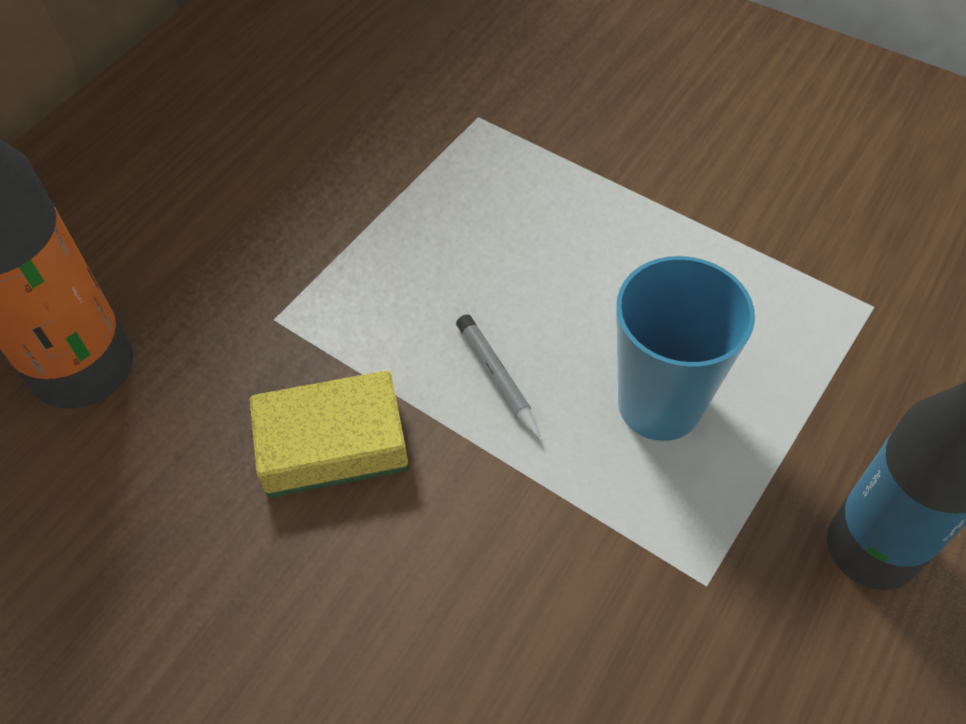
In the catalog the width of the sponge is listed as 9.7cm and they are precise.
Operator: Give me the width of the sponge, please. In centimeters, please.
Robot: 9.7cm
